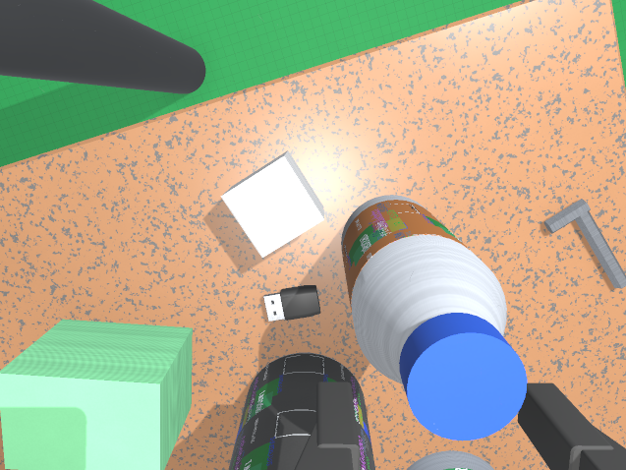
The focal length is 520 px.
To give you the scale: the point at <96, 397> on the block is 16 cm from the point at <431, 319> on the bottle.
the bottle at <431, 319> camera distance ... 13.9 cm
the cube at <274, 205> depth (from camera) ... 23.1 cm
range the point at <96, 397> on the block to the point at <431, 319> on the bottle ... 16 cm
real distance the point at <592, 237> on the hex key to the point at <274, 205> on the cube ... 16 cm
